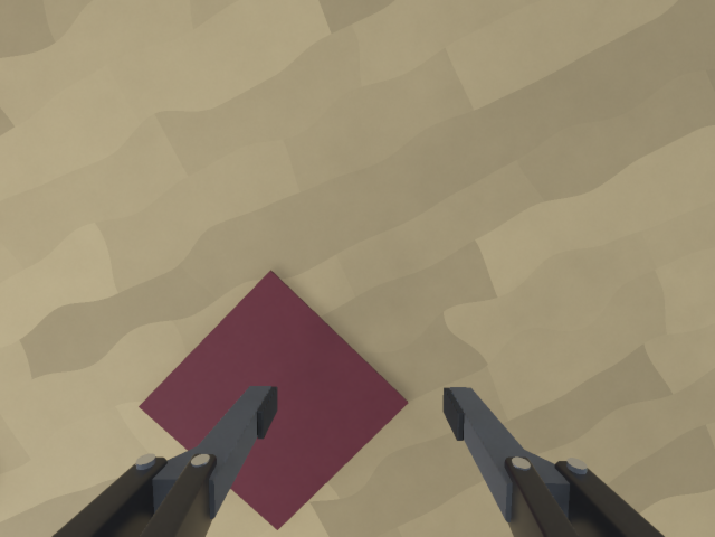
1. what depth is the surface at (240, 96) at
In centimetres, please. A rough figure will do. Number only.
15
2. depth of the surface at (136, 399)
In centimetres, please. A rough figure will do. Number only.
17
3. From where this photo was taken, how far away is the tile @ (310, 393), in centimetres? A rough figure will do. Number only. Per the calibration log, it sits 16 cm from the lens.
16
